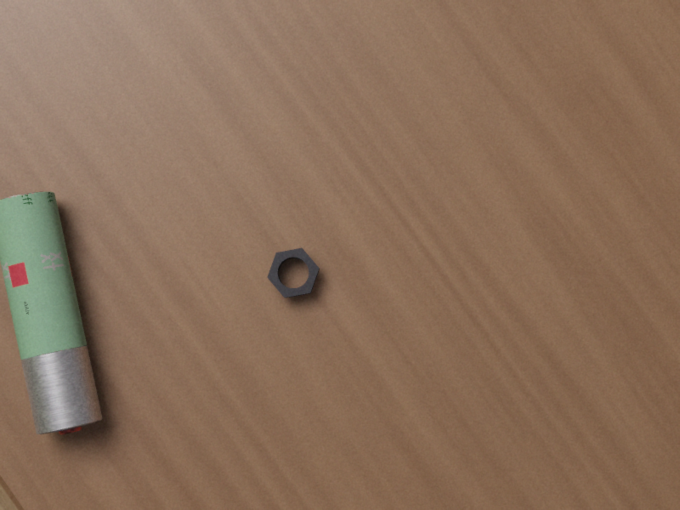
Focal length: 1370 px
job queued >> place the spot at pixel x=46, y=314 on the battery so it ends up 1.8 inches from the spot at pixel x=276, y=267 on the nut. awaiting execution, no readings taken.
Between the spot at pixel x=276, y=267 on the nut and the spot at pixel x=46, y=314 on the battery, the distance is 2.5 inches.
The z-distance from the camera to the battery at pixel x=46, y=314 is 14.6 inches.
